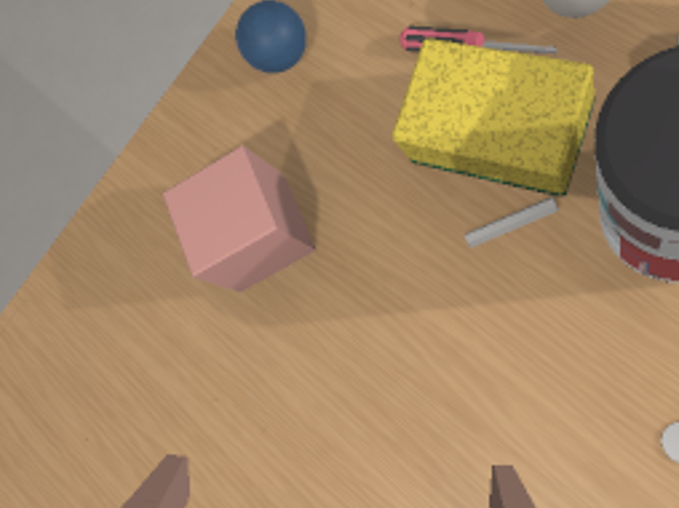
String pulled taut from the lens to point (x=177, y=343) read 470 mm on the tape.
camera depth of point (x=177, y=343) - 470 mm
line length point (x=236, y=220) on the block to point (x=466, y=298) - 140 mm
